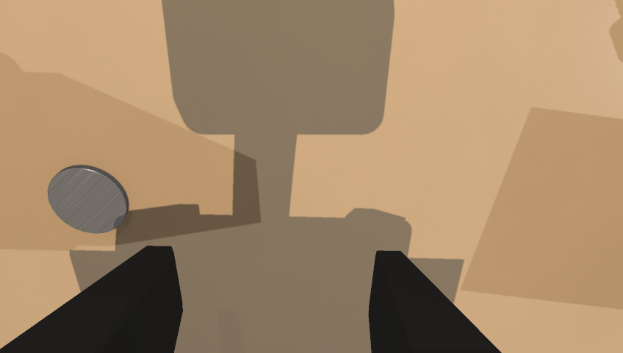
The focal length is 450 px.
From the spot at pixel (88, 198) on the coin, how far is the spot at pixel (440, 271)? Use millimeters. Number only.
98
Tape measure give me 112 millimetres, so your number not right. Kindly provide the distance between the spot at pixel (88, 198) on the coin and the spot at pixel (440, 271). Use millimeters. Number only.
112
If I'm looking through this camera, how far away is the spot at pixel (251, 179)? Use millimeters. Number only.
131
